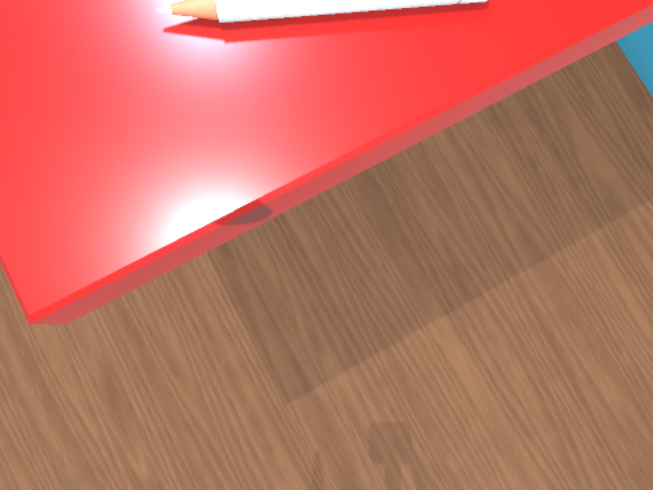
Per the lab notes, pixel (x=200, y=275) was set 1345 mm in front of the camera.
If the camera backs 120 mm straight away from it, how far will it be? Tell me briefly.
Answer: Going by the figure you gave, it's 1465 mm.
